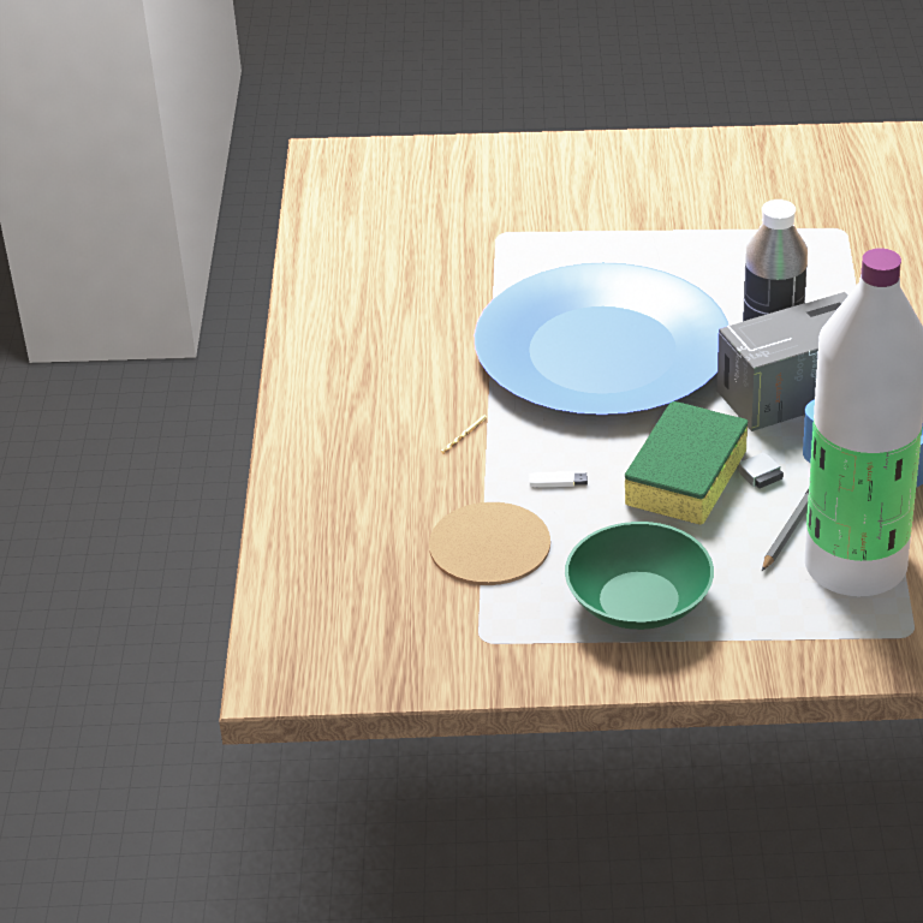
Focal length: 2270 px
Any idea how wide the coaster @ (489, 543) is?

0.3 feet

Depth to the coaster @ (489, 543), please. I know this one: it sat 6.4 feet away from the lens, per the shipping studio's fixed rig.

6.4 feet

